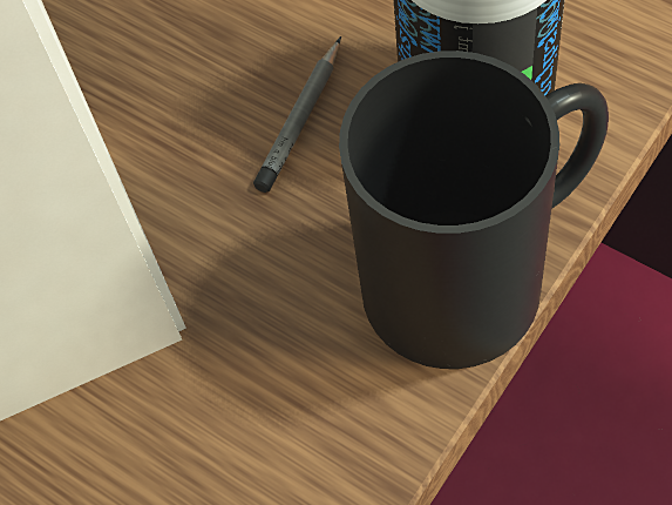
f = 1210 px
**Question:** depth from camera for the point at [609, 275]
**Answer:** Around 145.1cm.

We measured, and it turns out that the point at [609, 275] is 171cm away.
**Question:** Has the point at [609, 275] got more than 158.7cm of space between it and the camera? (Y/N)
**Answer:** Y

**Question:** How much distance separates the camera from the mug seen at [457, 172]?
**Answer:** That's 59cm.

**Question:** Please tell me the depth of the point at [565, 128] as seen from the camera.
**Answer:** 64.7cm.

